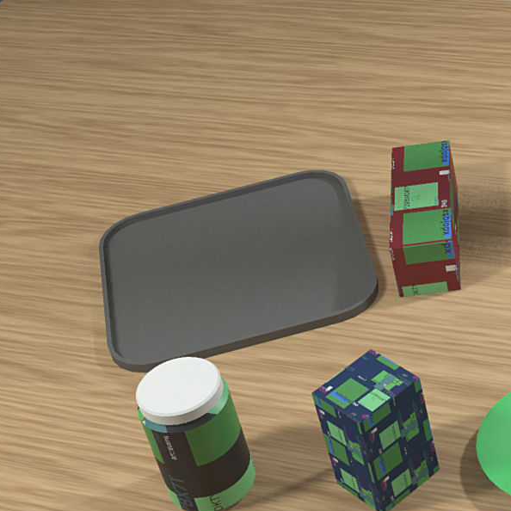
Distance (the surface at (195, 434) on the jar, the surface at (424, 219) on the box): 40 cm.
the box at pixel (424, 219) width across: 8 cm.
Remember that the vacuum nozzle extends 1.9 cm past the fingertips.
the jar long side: 15 cm.
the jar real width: 9 cm.
